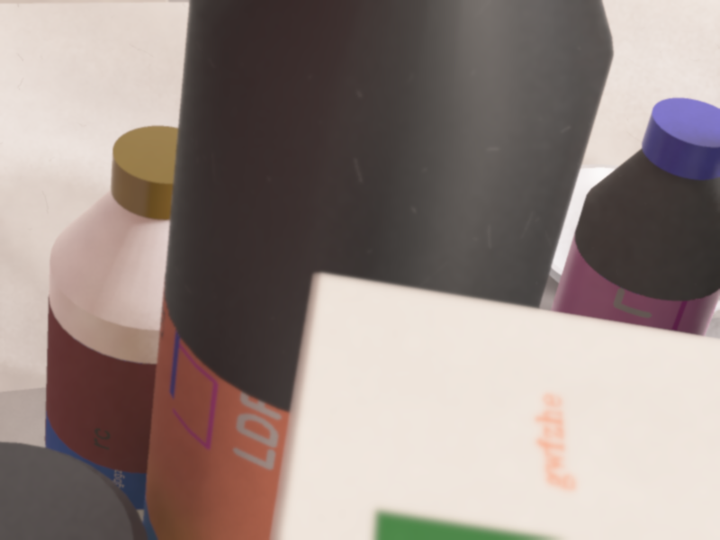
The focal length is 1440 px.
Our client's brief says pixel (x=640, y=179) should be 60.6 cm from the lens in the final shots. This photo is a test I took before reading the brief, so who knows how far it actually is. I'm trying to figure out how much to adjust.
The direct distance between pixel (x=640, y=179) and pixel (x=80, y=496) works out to 23 cm.
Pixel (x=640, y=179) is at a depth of 48.3 cm.
